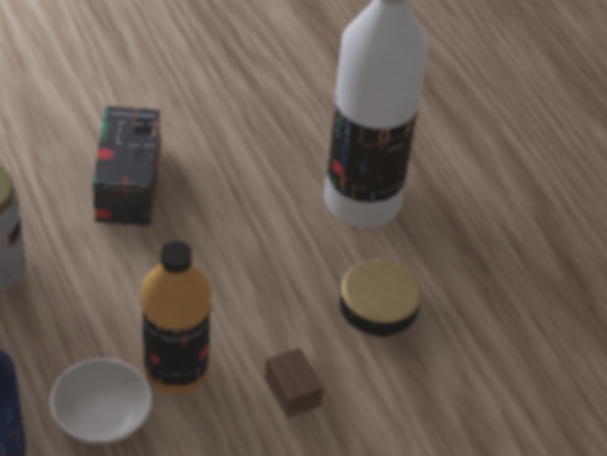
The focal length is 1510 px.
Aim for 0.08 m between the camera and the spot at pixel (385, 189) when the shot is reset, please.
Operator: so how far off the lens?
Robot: around 1.66 m
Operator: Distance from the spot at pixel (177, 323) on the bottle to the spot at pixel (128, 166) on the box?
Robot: around 0.27 m
